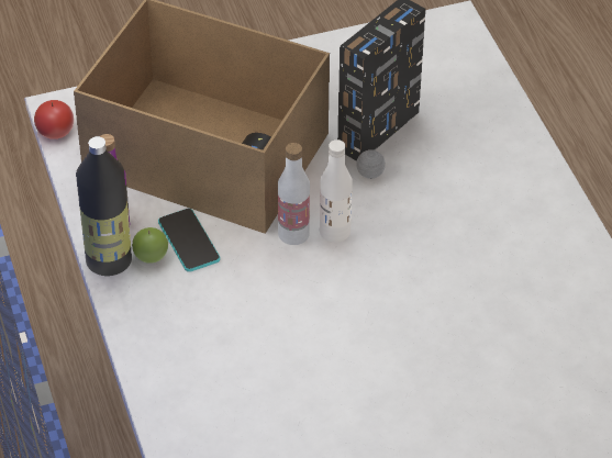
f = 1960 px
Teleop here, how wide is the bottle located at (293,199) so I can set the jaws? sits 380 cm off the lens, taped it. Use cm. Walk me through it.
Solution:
Depth ≈ 380.0 cm (your figure)
Endpoints: (278, 193), (309, 193)
Size in the image = 309 − 278 = 31 px
Actual size = depth × size in the image / focal length = 380.0 × 31 / 1960 = 6.0 cm
